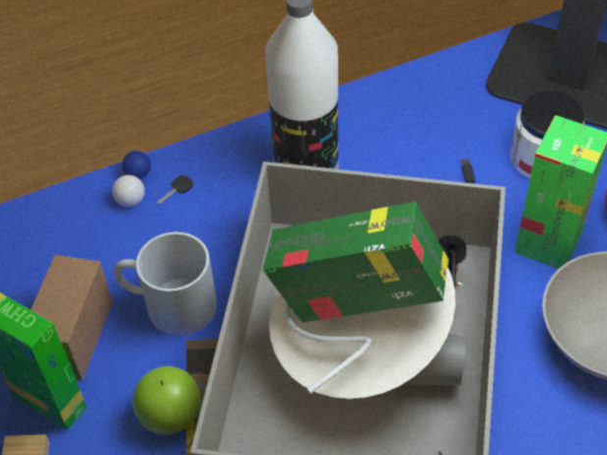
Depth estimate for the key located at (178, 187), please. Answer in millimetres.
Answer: 1449
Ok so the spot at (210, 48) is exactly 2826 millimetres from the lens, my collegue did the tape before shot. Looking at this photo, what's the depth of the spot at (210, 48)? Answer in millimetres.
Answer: 2826
